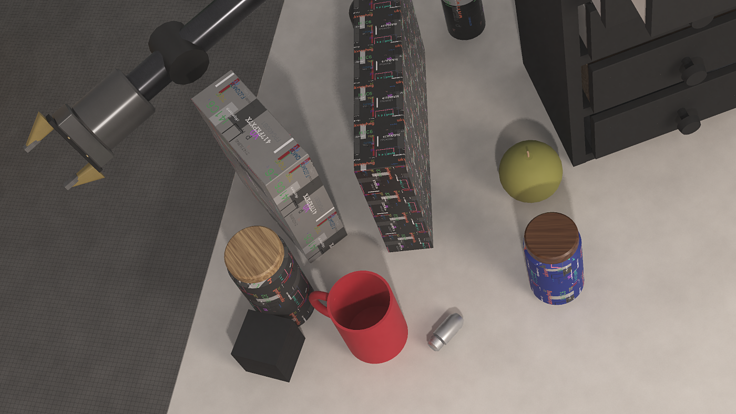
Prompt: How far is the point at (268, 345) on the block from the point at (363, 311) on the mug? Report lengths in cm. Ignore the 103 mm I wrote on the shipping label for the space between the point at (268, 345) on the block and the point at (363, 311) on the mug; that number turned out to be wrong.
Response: 12.8 cm

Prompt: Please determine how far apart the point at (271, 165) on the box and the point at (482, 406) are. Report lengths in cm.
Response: 36.3 cm

